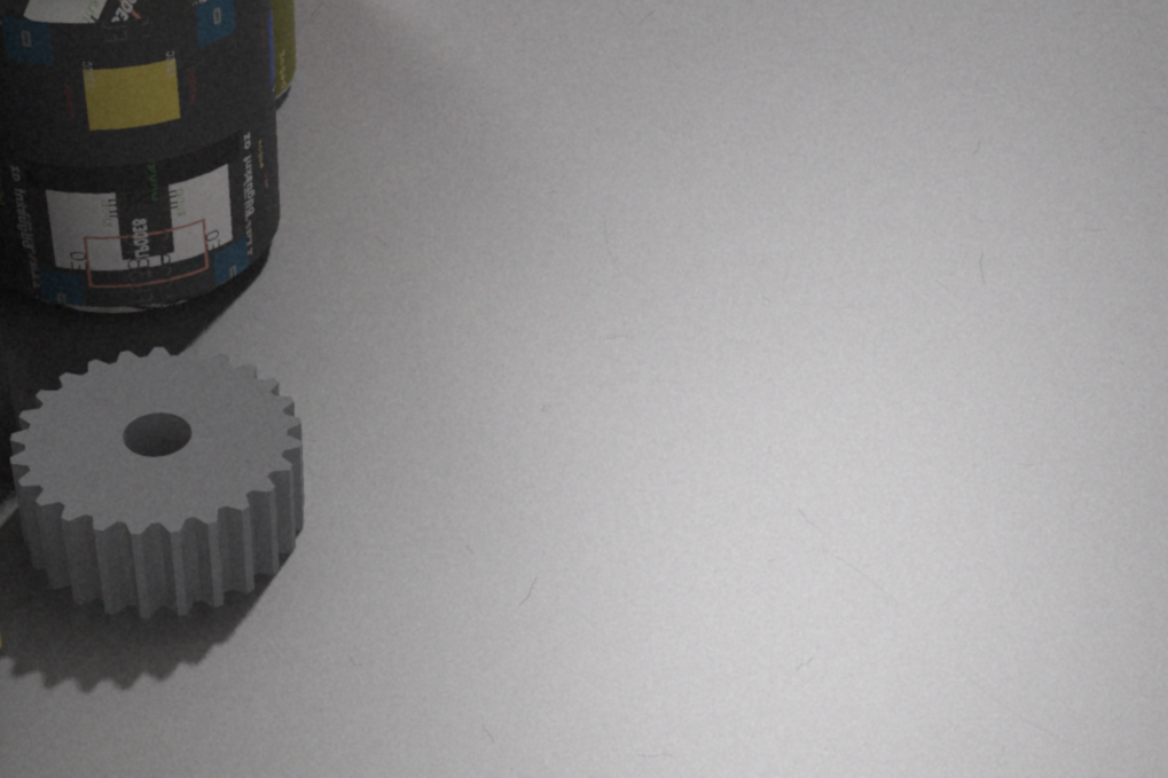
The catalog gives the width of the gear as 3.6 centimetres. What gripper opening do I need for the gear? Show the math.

True size ≈ 3.6 cm (as stated)
So the width is 3.6 cm.
